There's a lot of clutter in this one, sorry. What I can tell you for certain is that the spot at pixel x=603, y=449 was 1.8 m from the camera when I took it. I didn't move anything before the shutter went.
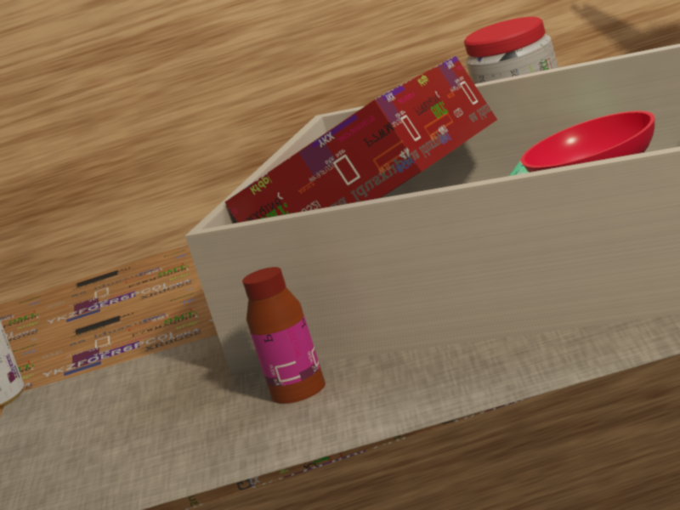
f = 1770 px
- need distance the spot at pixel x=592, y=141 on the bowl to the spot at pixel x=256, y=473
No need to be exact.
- about 0.3 m
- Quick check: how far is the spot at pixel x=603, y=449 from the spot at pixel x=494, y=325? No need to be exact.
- about 0.7 m
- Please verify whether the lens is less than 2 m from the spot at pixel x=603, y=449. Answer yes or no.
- yes
